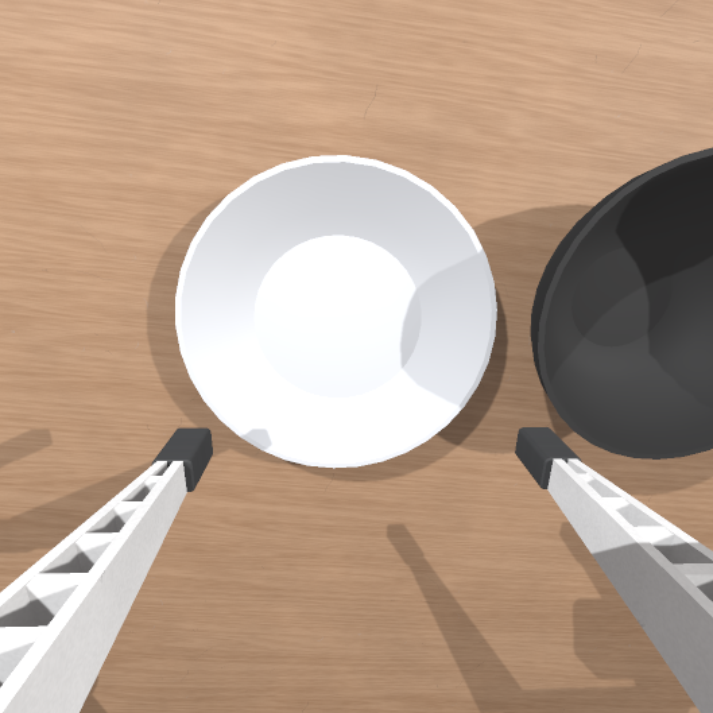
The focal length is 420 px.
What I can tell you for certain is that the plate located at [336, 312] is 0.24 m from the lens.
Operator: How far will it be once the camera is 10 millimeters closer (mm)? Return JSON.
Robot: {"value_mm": 230}
